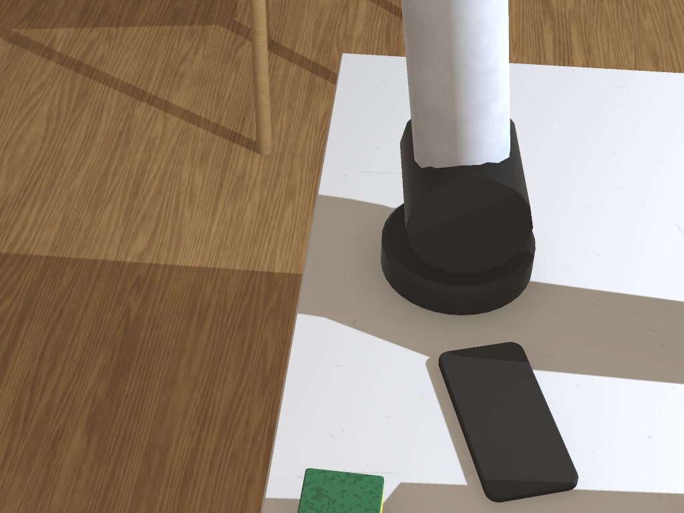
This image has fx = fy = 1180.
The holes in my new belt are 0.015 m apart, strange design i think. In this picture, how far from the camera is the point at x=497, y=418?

About 0.934 m.

